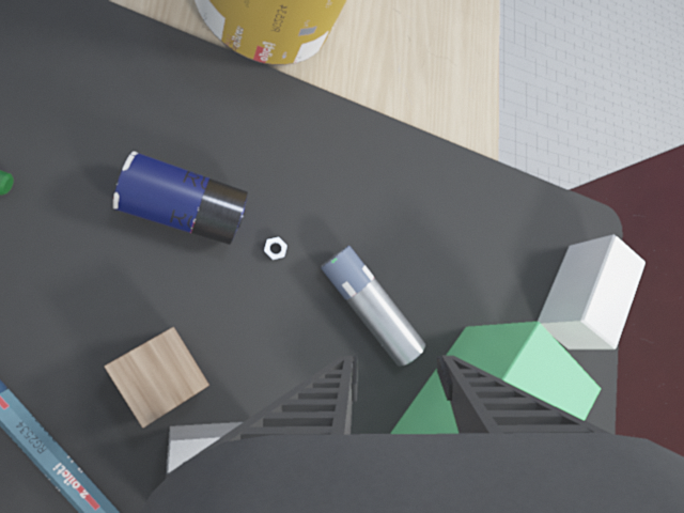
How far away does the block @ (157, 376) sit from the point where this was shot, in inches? Approximately 7.3 inches.
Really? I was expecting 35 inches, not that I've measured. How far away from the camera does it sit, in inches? Approximately 7.3 inches.
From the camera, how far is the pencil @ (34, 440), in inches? Approximately 7.2 inches.
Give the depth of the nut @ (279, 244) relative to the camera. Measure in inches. Approximately 9.2 inches.
